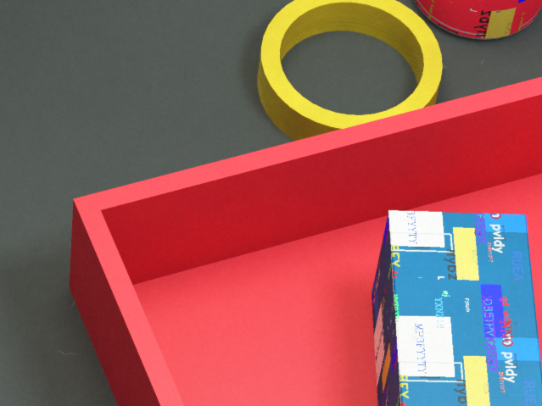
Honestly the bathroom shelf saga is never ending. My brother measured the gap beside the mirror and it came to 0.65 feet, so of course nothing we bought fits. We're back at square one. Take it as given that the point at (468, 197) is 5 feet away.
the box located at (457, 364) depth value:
4 feet
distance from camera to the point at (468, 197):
5 feet
